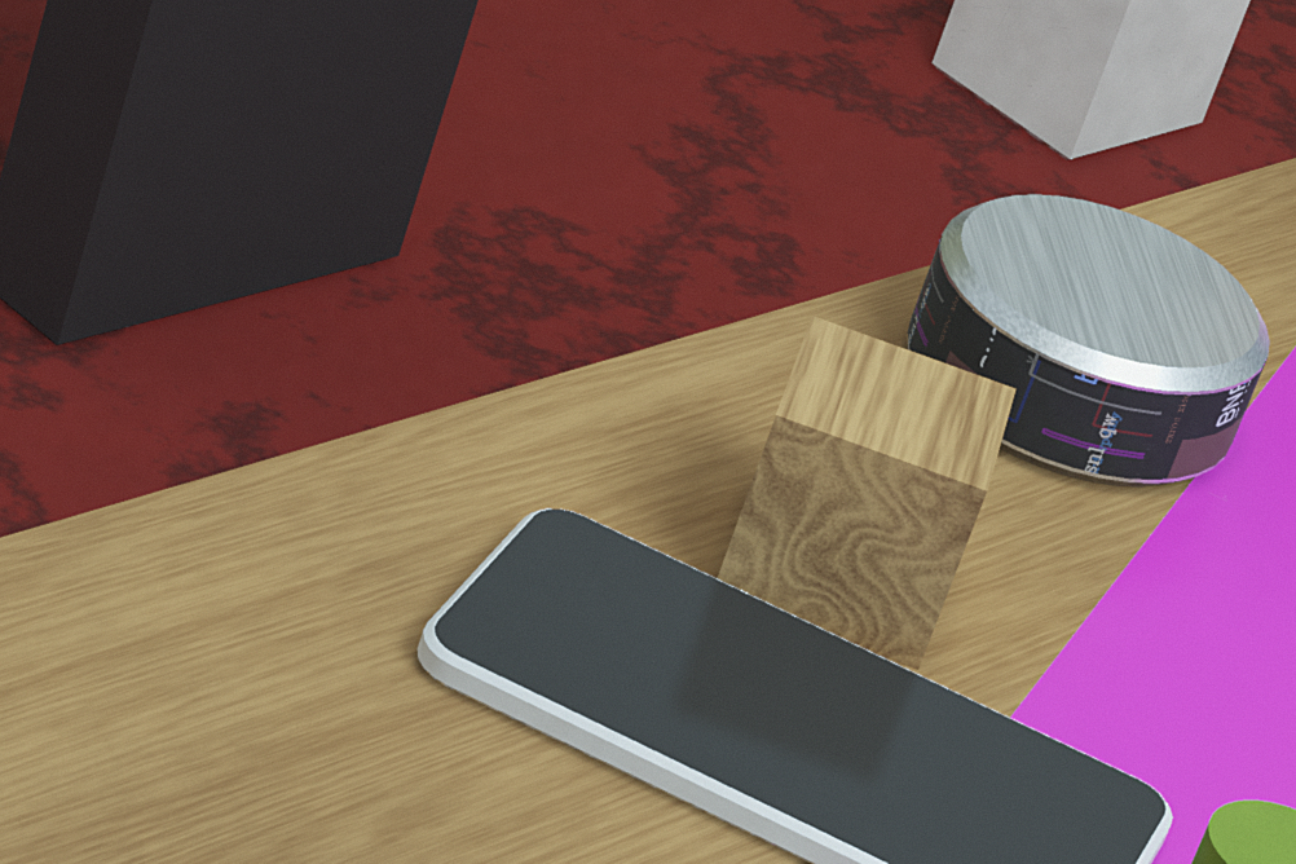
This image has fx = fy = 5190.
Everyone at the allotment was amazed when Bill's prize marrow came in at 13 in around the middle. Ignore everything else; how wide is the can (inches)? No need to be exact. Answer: 3 in
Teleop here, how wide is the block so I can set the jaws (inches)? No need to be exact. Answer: 2 in
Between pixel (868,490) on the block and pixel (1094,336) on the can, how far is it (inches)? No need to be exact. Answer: 5 in
